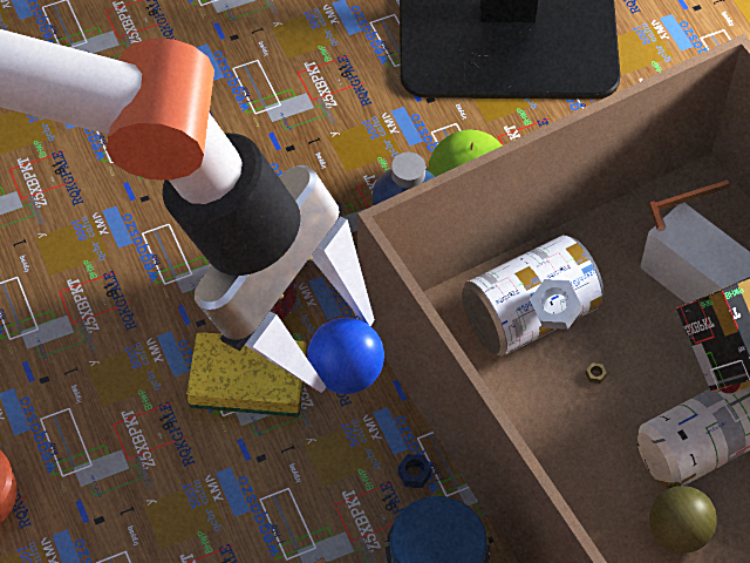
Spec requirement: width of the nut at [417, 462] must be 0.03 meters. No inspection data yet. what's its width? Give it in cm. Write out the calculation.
Distance from the camera ≈ 163.9 cm
Edges: (397, 470), (430, 470)
Size in pixels = 430 - 397 = 33 px
Focal length ≈ 1880 px
Physical size = distance from the camera * size in pixels / focal length = 163.9 * 33 / 1880 = 2.9 cm
